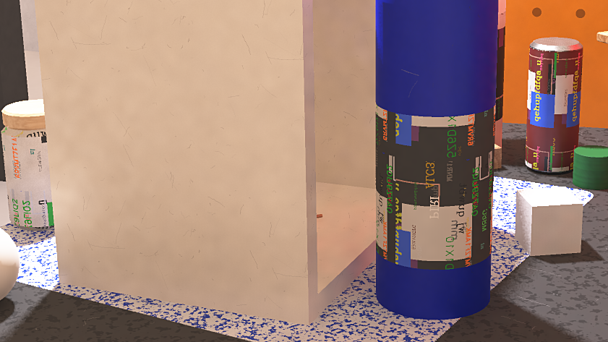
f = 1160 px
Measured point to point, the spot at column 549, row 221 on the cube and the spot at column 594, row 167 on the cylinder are 19 cm apart.
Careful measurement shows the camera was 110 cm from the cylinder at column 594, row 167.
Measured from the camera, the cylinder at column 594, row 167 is 110 cm away.
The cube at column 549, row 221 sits 94 cm from the camera.
